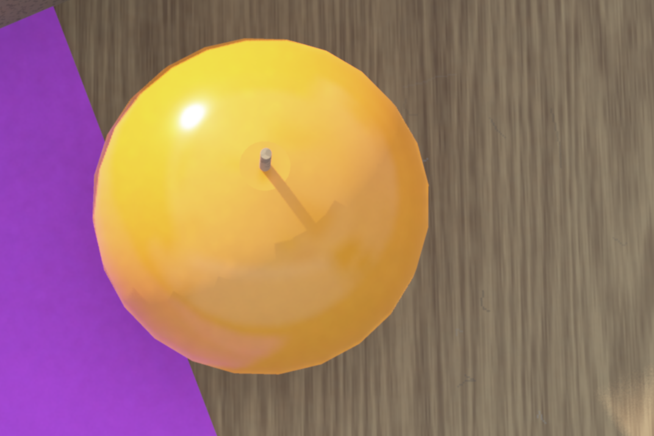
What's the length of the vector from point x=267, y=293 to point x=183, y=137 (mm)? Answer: approximately 39 mm
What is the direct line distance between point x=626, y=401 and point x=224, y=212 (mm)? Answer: approximately 125 mm
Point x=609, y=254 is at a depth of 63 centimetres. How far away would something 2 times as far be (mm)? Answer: 1260 mm
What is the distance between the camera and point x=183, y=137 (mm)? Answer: approximately 560 mm
